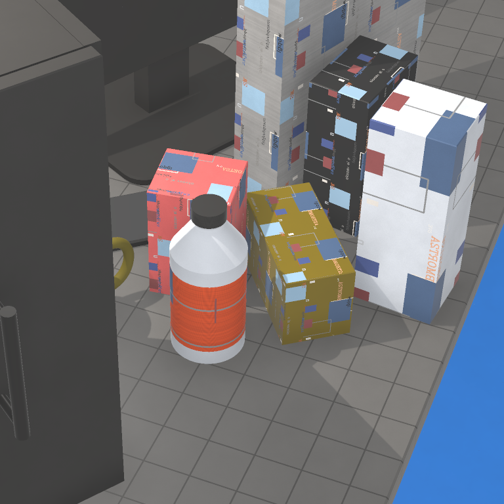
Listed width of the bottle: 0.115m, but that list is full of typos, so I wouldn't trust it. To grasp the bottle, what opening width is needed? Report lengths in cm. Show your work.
Depth ~ 120.1 cm
Endpoints: (170, 278), (246, 278)
Span in pixels = 246 - 170 = 76 px
Focal length ~ 1420 px
Actual span = depth * span in pixels / focal length = 120.1 * 76 / 1420 = 6.4 cm
